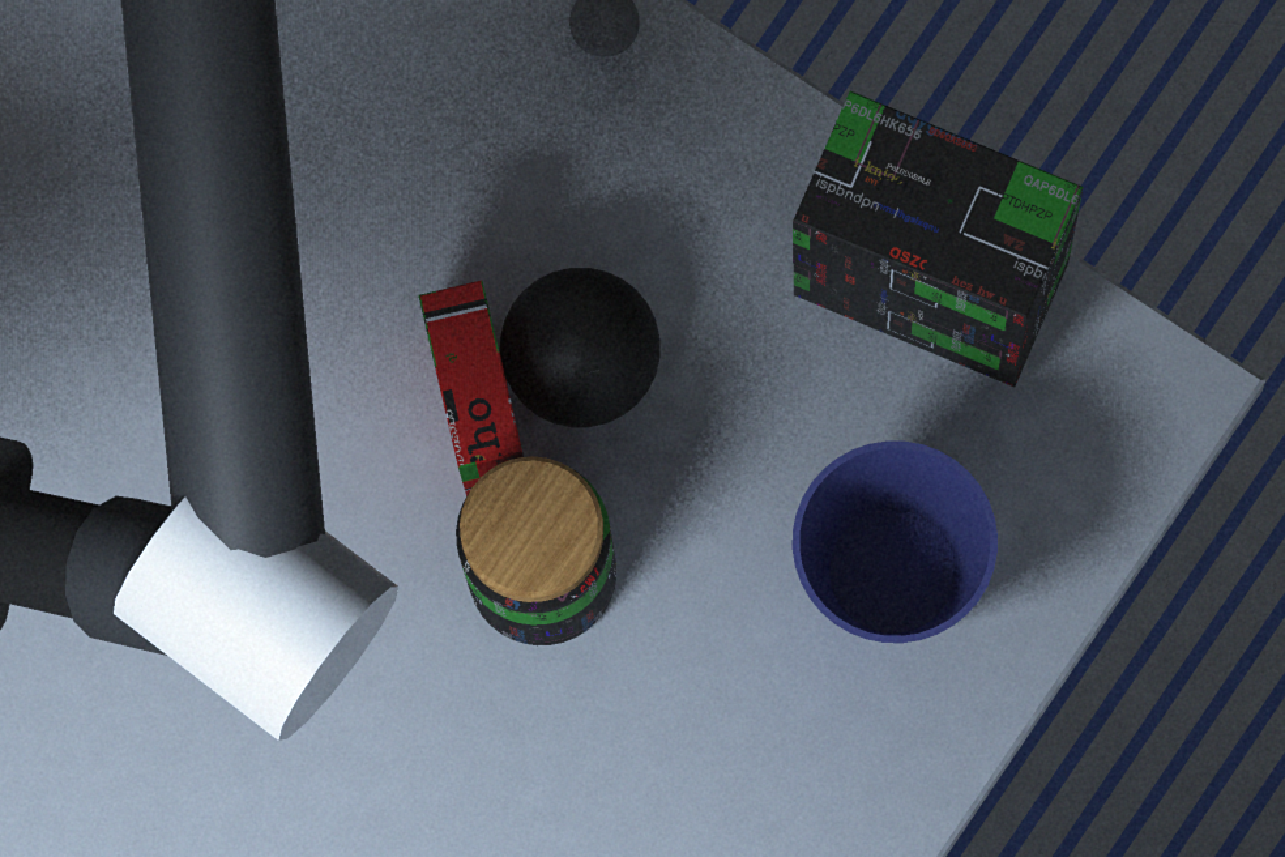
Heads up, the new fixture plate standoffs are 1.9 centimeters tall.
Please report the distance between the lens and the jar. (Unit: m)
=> 2.69 metres, roughly.
